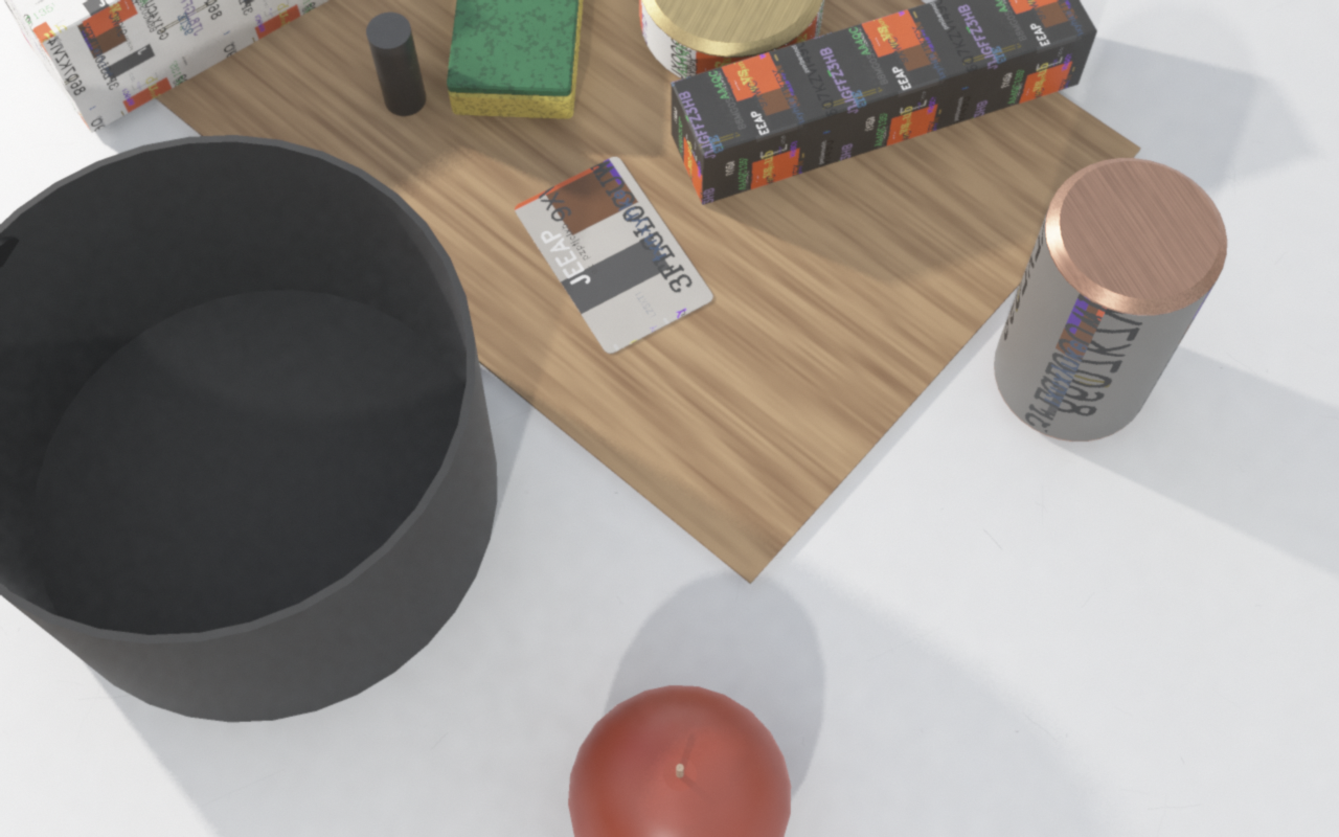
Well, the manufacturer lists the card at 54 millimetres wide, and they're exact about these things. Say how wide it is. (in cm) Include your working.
True size: about 5.4 cm (as stated)
Answer: 5.4 cm
